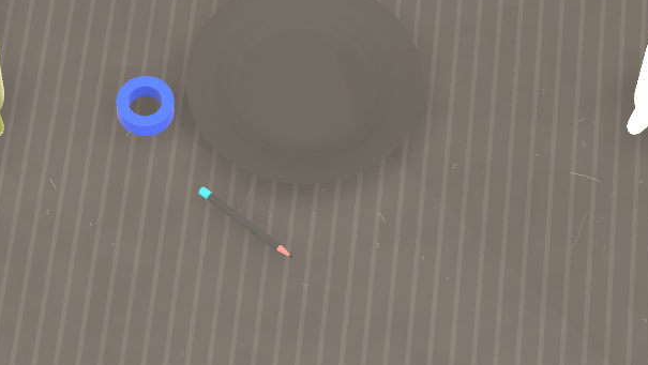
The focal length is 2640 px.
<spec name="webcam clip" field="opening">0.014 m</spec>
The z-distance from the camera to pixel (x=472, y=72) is 2.52 m.
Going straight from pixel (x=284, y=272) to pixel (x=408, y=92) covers 0.21 m.
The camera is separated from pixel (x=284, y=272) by 2.41 m.
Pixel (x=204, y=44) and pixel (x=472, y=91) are 0.26 m apart.
